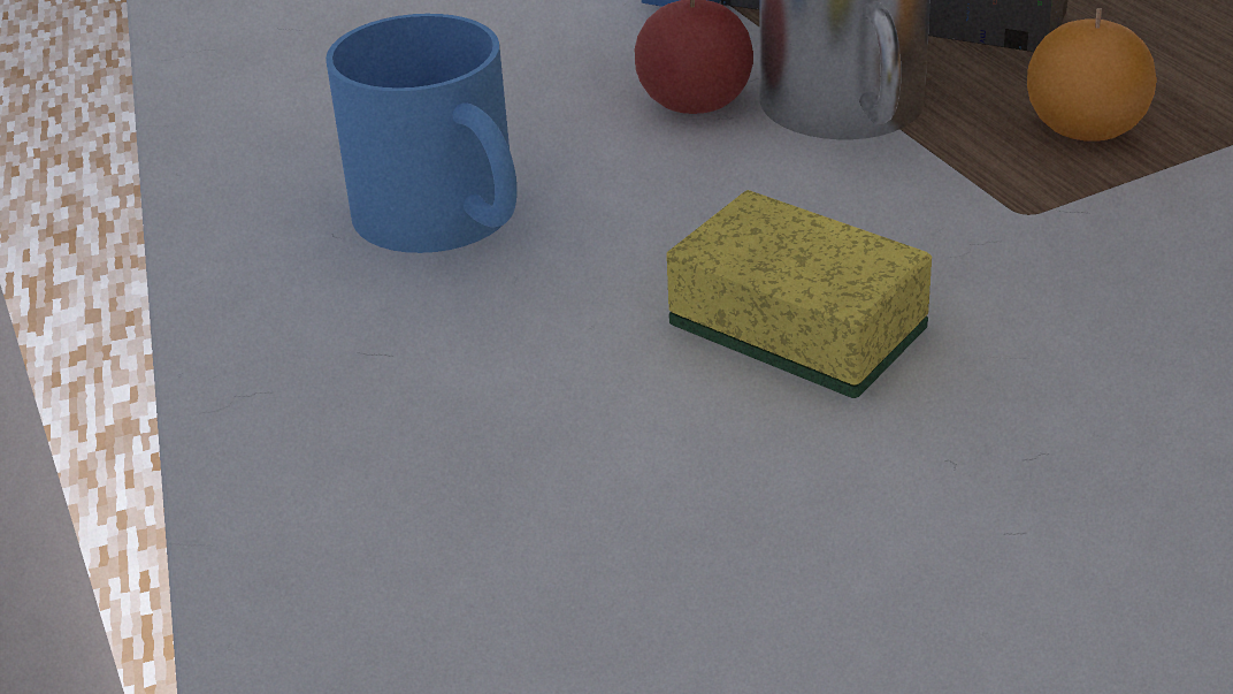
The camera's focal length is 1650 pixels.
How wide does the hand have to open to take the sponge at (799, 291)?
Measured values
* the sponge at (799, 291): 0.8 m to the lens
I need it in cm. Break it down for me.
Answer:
Depth ~ 80.0 cm, as given
Edges: (770, 364), (822, 216)
Span in pixels = sqrt((822 - 770)**2 + (364 - 216)**2) = 157 px
Actual span = depth * span in pixels / focal length = 80.0 * 157 / 1650 = 7.6 cm
